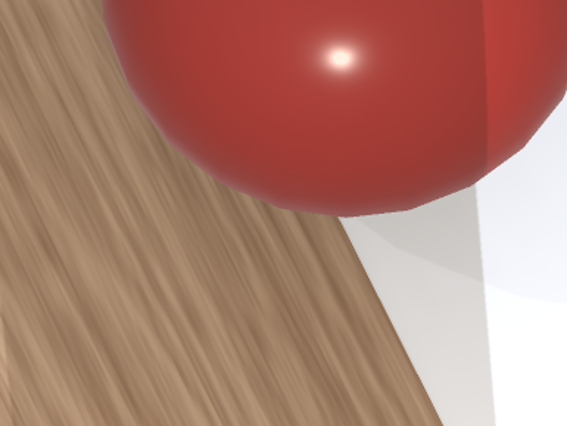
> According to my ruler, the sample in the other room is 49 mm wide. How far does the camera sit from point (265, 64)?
Maybe 553 mm.
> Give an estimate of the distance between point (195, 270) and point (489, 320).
roughly 42 mm
